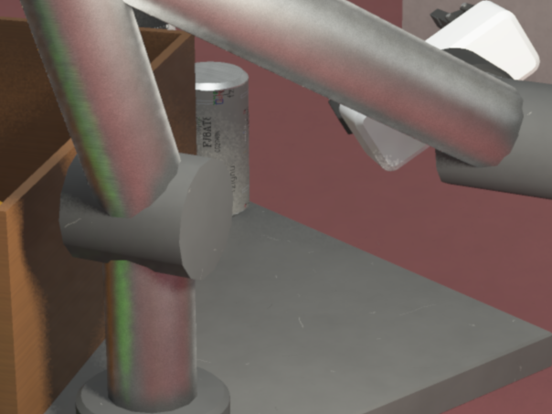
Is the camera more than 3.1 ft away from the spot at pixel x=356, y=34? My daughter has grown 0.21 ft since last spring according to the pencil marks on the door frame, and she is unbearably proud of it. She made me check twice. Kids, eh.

yes

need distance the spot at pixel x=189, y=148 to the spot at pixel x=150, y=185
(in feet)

1.4 ft

